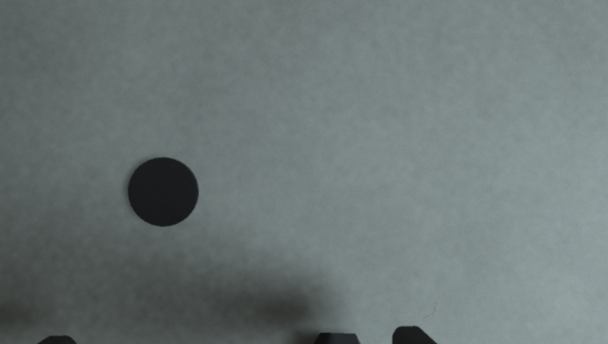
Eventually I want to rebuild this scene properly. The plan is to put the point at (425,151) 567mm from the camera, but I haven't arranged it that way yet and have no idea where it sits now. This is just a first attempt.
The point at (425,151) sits 126mm from the camera.
